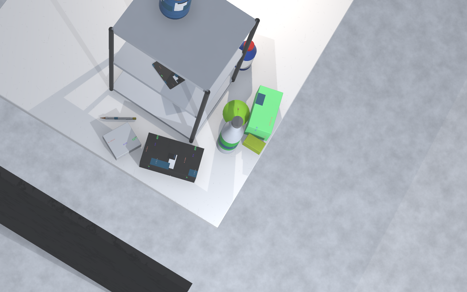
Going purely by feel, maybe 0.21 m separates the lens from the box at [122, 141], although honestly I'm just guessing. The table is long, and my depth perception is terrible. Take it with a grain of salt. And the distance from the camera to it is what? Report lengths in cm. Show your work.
Real size: about 8.5 cm
Endpoints: (108, 148), (134, 133)
Apparent size = sqrt((134 - 108)^2 + (148 - 133)^2) = 30 px
Focal length: about 840 px
Depth = focal length * real size / apparent size = 840 * 8.5 / 30 = 238.0 cm
